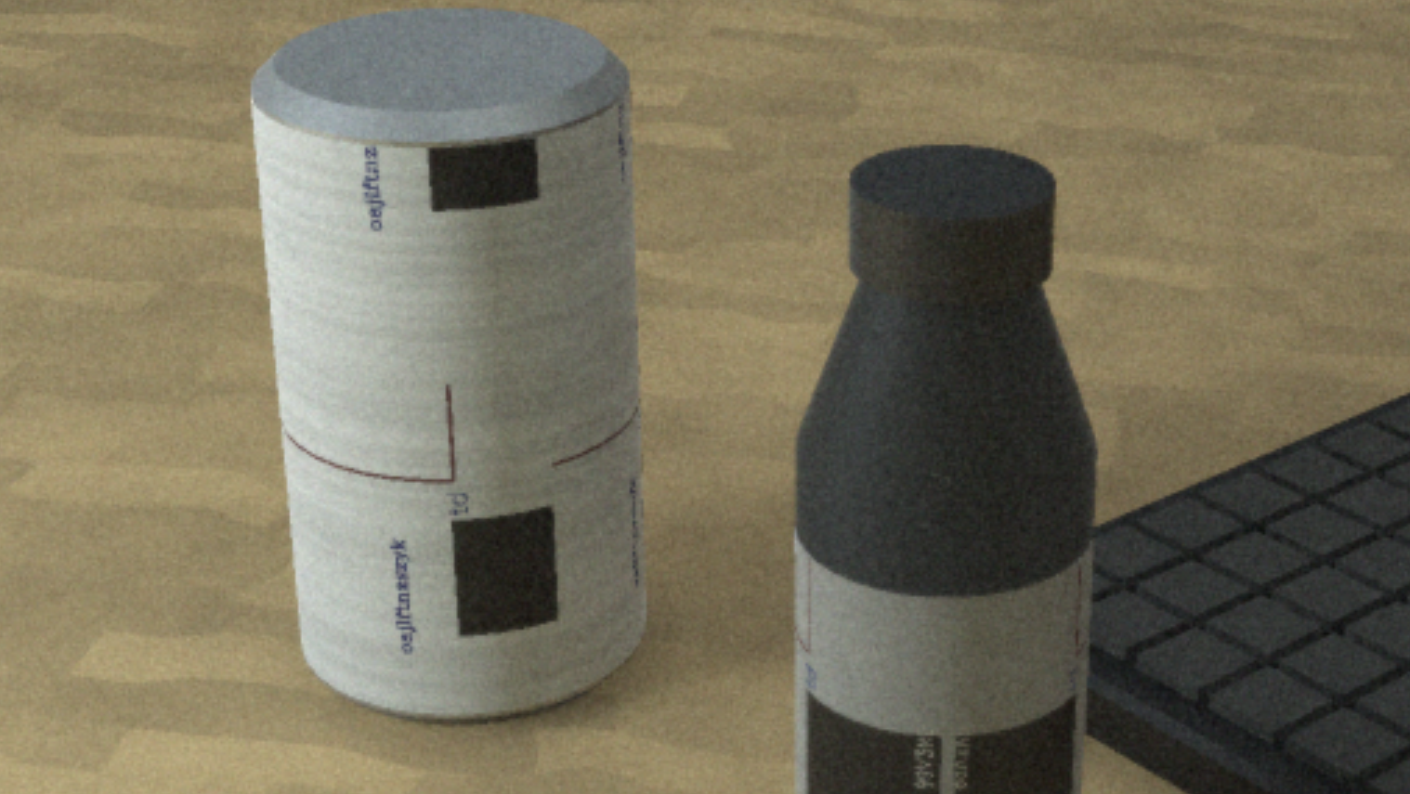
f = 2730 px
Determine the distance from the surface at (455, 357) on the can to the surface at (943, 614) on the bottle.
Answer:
12.5 centimetres
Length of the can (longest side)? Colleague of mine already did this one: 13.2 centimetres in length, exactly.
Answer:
13.2 centimetres
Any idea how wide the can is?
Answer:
6.4 centimetres
